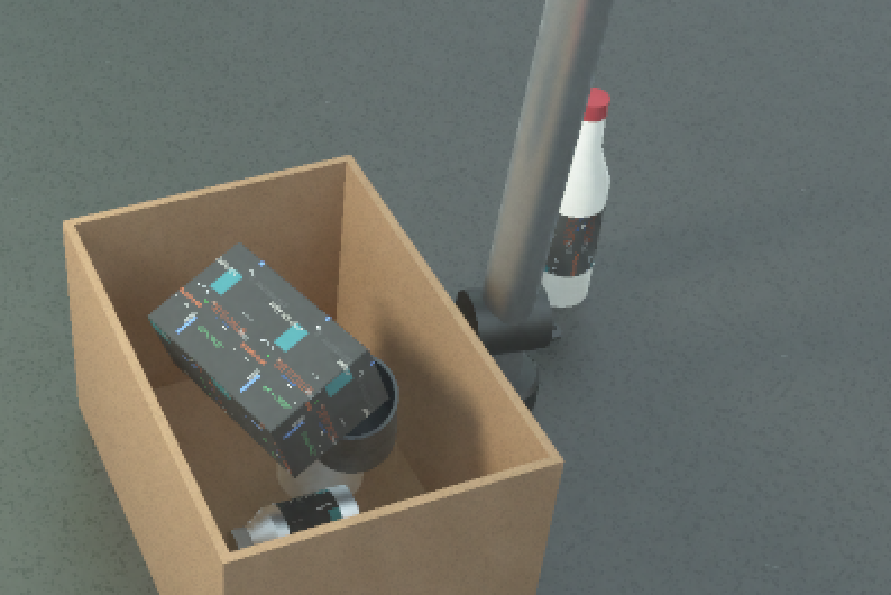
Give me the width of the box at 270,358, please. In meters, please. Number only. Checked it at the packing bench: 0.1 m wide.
0.1
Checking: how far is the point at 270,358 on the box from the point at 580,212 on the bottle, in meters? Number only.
0.4
